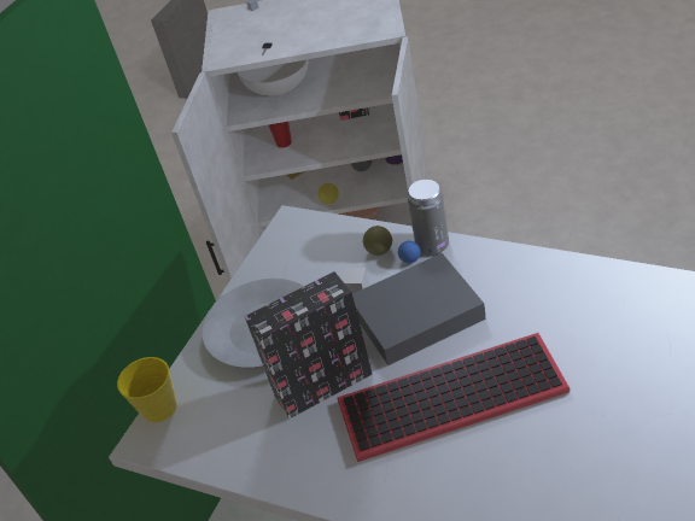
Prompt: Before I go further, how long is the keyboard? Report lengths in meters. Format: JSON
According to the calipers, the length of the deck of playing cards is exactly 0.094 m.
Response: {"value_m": 0.35}

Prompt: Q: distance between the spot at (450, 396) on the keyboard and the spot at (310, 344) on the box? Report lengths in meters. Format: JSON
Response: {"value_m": 0.24}

